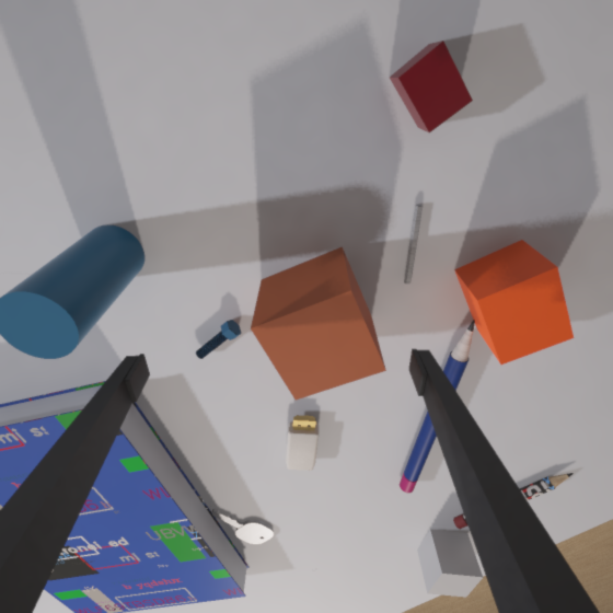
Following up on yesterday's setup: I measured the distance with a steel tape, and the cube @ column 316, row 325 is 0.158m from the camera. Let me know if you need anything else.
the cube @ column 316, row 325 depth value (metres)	0.158
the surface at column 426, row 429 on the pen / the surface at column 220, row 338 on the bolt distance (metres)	0.139
